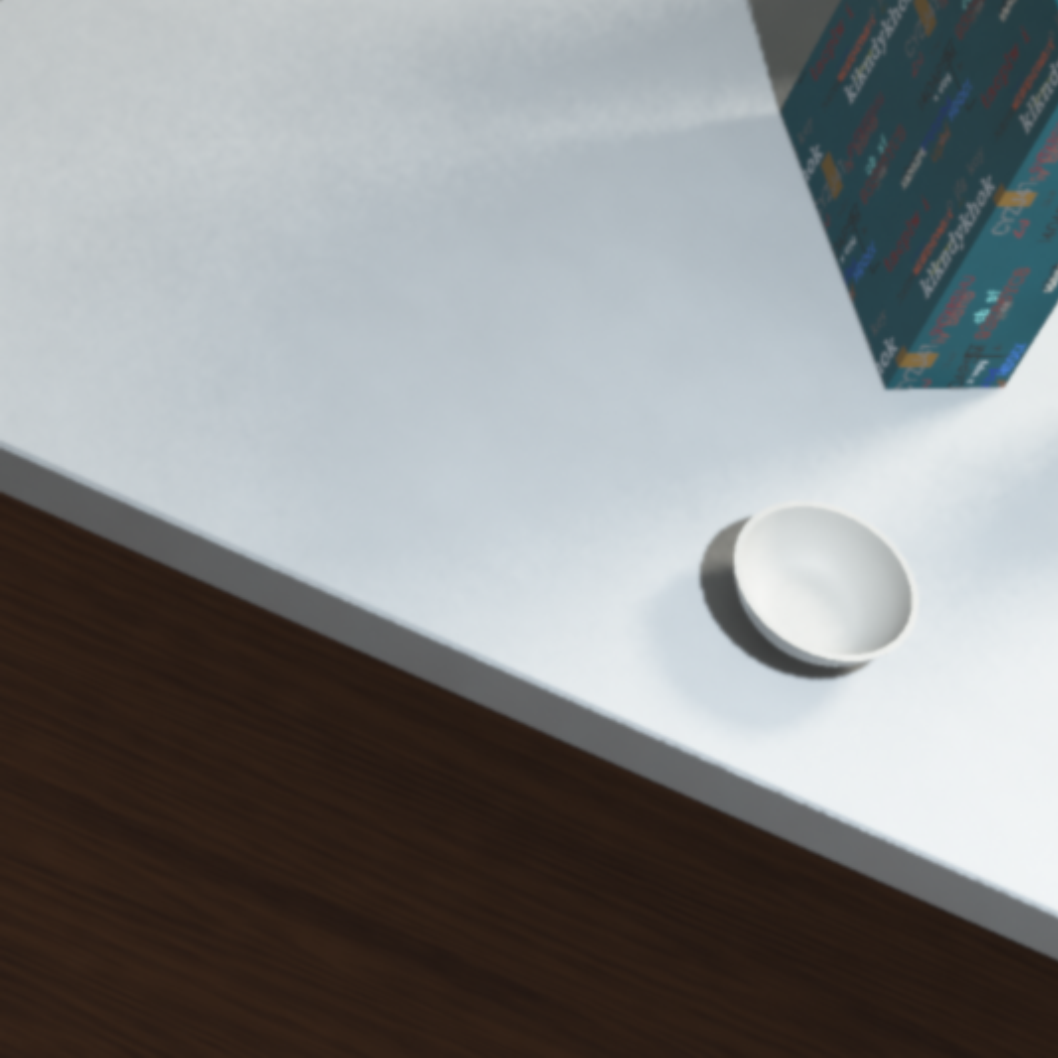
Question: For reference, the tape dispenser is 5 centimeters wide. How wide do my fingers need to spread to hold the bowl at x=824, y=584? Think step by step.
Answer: Distance from the camera ≈ 225.1 cm
Endpoints: (737, 583), (914, 583)
Span in pixels = 914 − 737 = 177 px
Focal length ≈ 5030 px
Actual span = distance from the camera × span in pixels ÷ focal length = 225.1 × 177 ÷ 5030 = 7.9 cm
